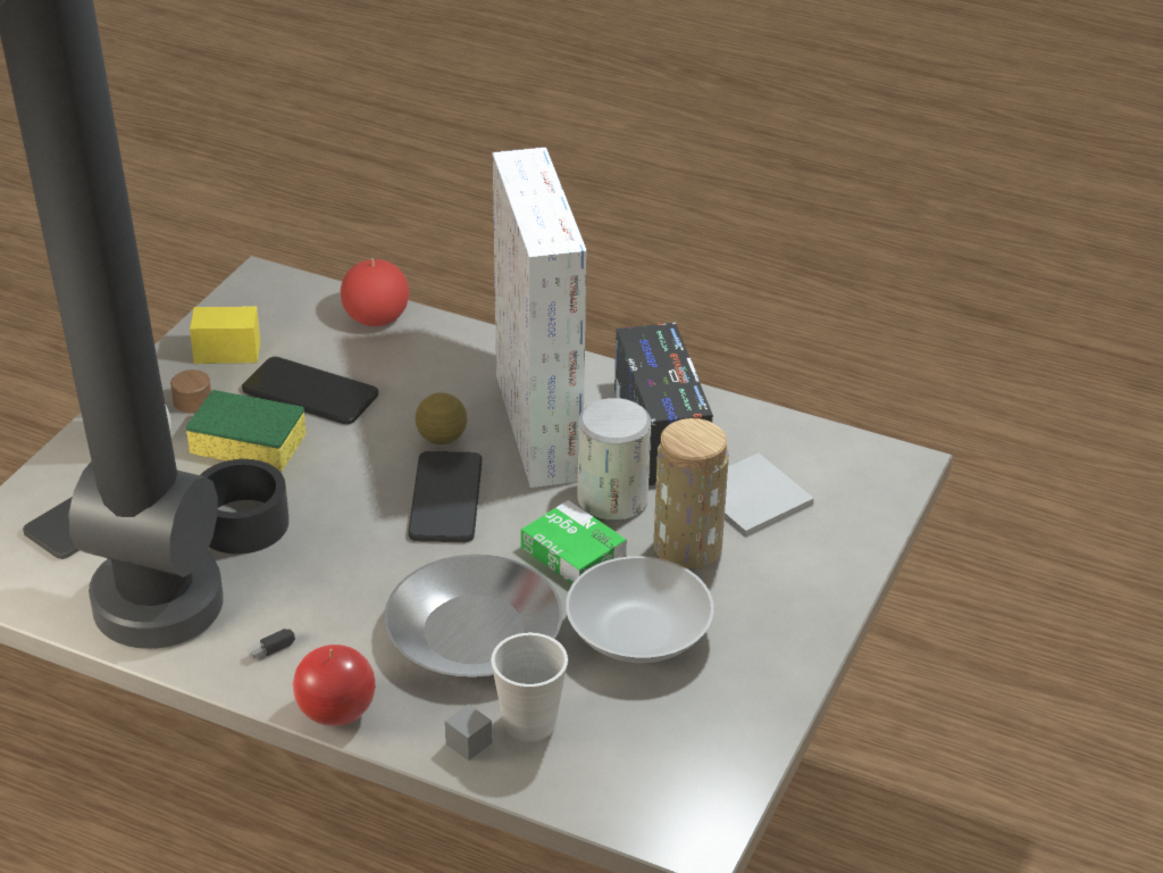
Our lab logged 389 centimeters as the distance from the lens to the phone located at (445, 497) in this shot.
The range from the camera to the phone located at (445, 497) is 389 centimeters.
